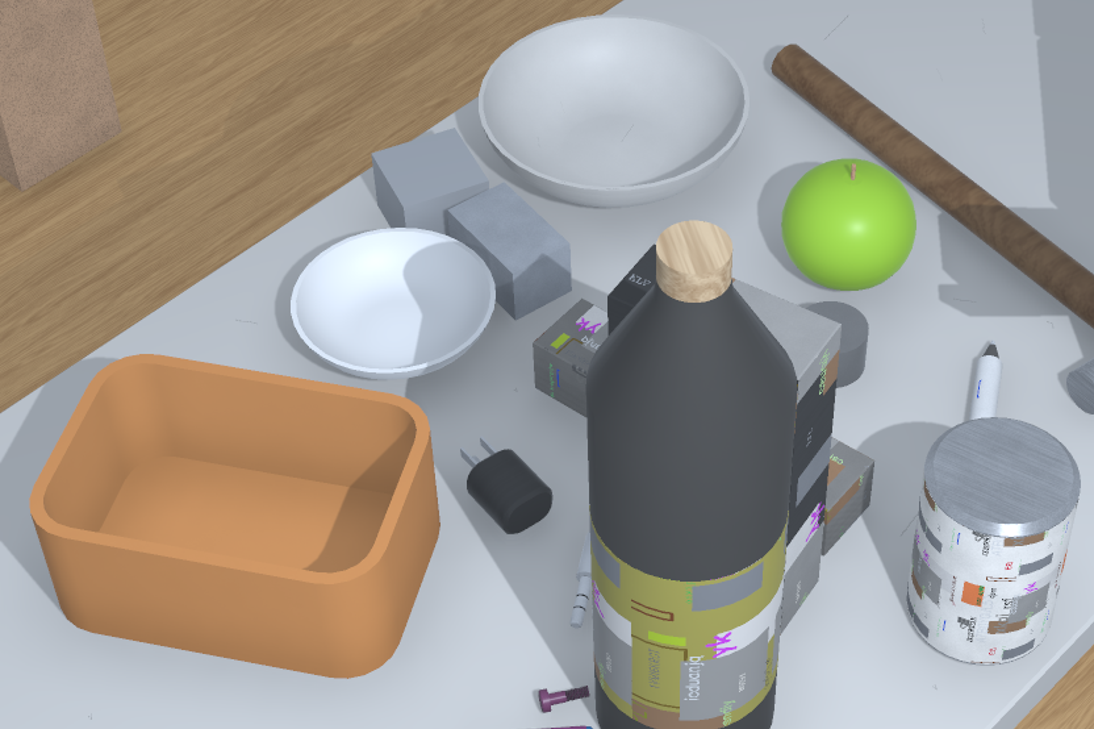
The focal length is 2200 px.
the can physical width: 7 cm
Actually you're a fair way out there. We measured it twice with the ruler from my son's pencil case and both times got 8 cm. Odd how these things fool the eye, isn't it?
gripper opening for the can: 8 cm
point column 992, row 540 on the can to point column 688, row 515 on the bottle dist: 21 cm
